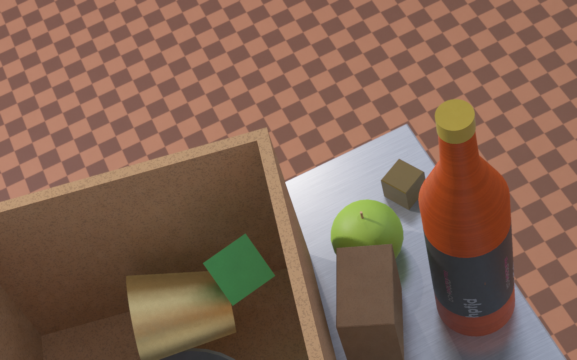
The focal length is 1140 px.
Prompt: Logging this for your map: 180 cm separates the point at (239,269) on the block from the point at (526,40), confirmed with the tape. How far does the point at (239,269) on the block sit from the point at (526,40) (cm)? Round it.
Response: 180

